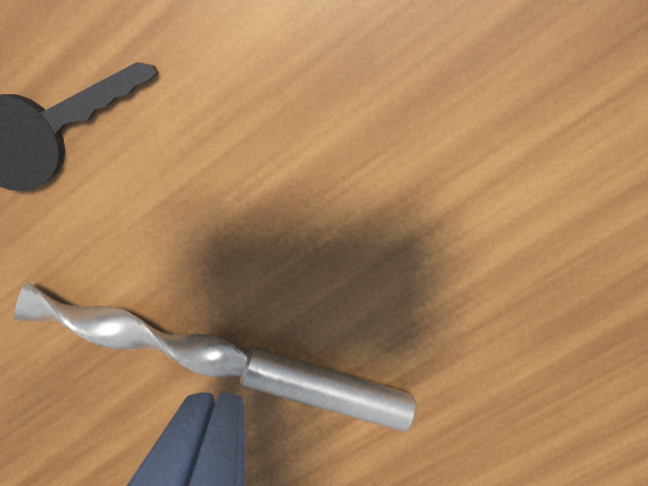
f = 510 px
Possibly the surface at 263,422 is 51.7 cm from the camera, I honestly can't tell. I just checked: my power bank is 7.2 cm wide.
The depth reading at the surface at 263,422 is 16.4 cm.
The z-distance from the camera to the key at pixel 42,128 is 12.7 cm.
